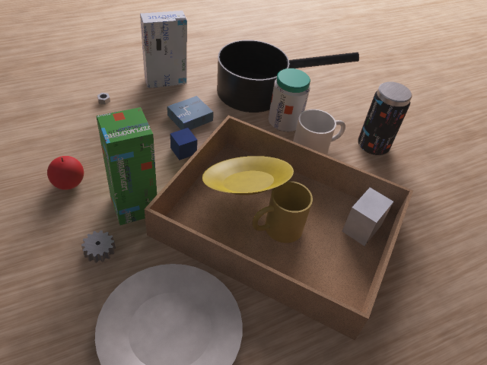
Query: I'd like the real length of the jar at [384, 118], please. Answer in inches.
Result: ~6.4 inches.
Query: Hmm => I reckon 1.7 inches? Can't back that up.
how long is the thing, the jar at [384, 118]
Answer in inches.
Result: ~6.4 inches.
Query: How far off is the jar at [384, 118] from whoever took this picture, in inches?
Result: ~38 inches.
